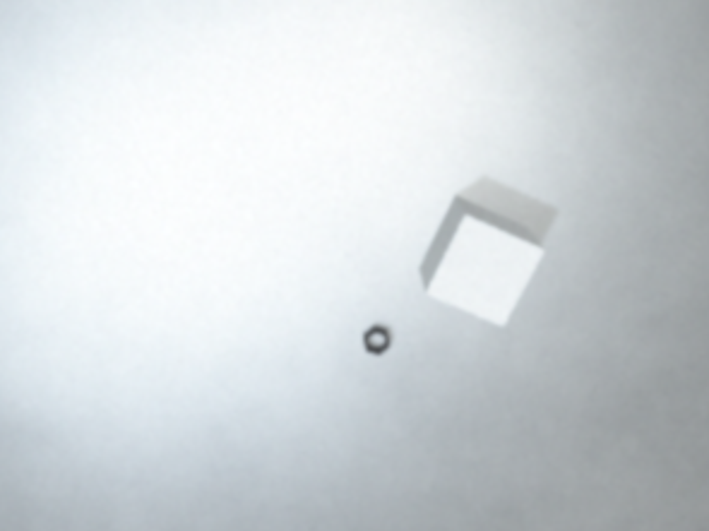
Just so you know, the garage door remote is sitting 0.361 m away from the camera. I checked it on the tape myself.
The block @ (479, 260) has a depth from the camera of 0.407 m.
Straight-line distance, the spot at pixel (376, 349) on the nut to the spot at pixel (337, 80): 0.131 m.
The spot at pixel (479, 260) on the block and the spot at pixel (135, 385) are 0.19 m apart.
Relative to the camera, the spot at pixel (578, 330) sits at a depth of 0.461 m.
